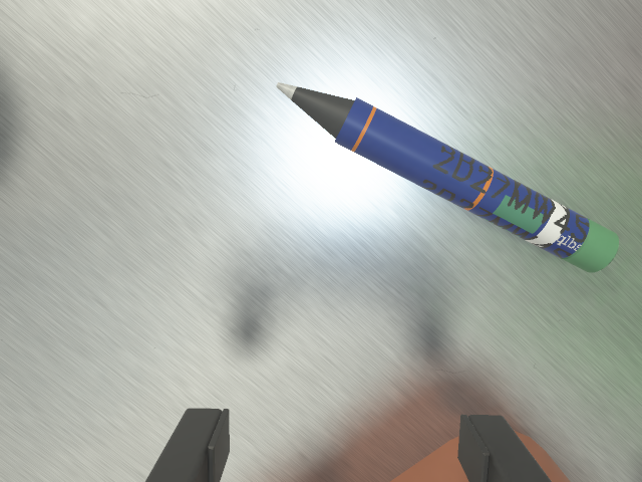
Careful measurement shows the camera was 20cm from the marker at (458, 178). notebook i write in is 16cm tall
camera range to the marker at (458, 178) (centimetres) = 20
